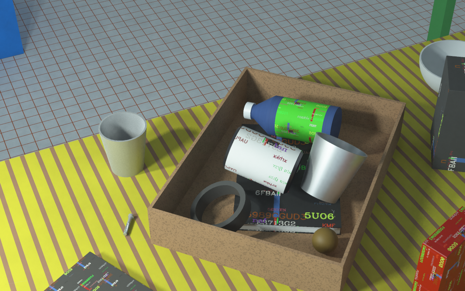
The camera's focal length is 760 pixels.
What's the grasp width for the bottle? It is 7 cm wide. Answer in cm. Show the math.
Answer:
Physical size = 7.0 cm, as given
So the width is 7.0 cm.
